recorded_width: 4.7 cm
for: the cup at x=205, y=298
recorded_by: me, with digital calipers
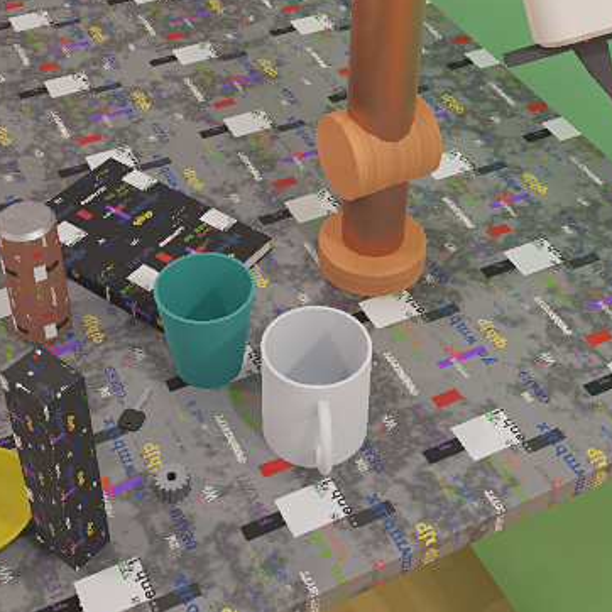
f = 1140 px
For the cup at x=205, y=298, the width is 4.7 cm.
